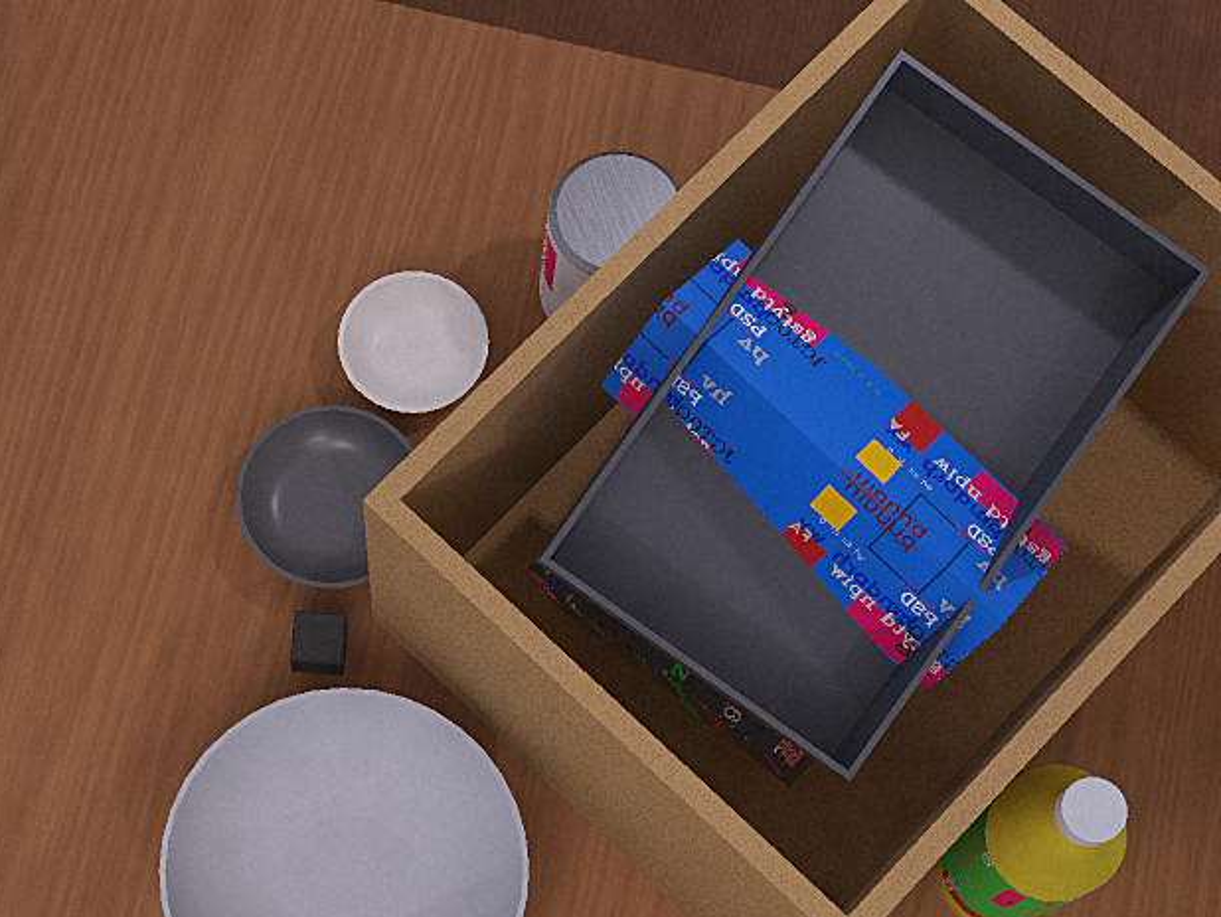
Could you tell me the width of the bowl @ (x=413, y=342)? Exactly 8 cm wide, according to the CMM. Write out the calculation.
Physical size ≈ 8.0 cm, as given
There's nothing to calculate: the width is 8.0 cm.
